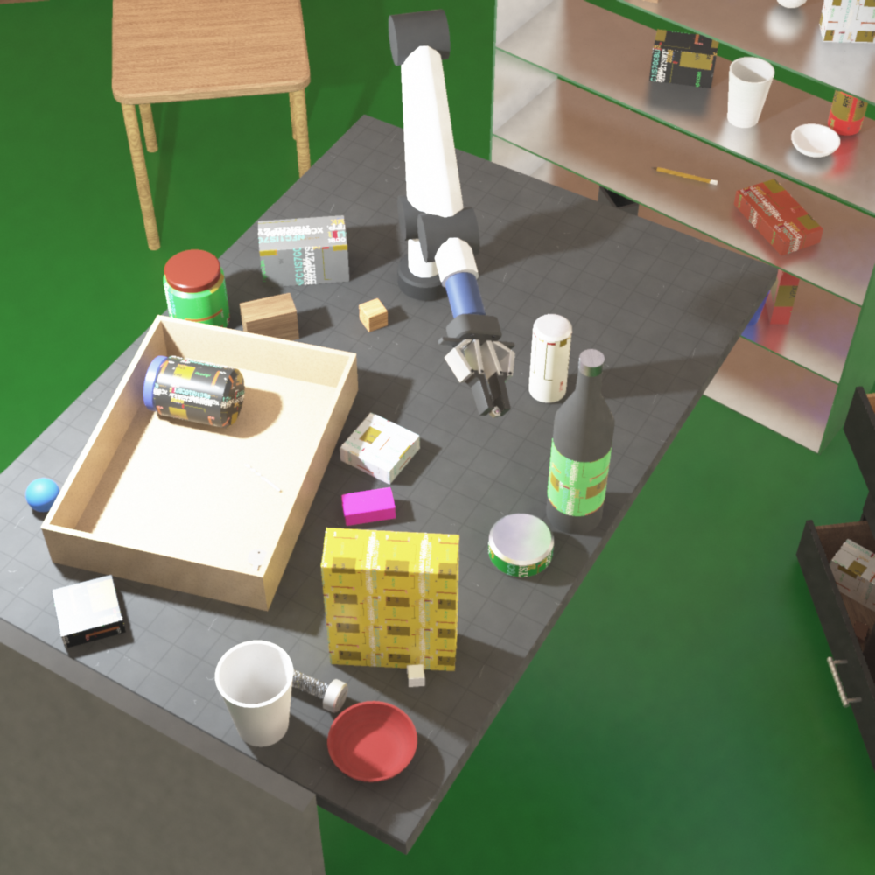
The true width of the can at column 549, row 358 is 0.05 m.
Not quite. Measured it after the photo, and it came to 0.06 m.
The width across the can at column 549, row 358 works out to 0.06 m.
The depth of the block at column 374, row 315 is 2.62 m.
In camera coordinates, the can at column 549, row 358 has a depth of 2.45 m.
